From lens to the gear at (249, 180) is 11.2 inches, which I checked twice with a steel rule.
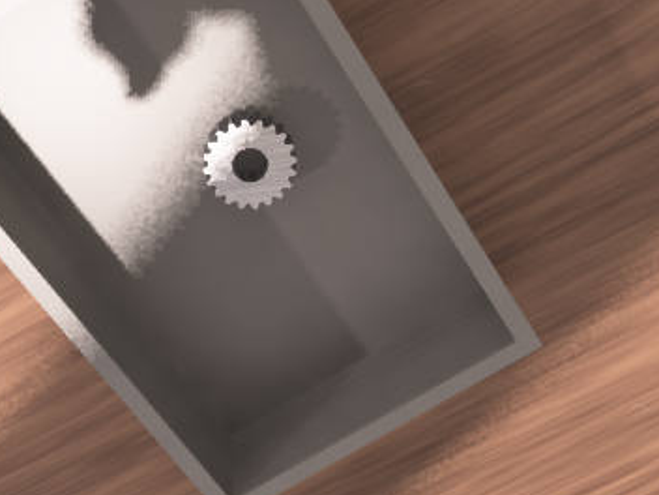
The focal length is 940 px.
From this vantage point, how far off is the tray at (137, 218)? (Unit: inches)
11.6 inches
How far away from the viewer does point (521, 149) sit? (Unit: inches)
12 inches
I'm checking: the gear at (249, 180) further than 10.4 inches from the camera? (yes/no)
yes
